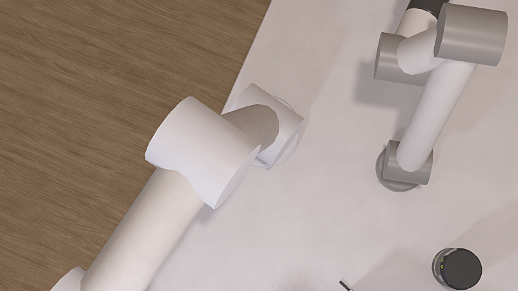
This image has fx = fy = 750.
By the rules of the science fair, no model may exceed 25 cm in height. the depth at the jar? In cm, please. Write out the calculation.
Physical size ~ 8.6 cm
Edges: (432, 264), (481, 272)
Size in pixels = sqrt((481 - 432)**2 + (272 - 264)**2) = 50 px
Distance = focal length * physical size / size in pixels = 750 * 8.6 / 50 = 129.0 cm
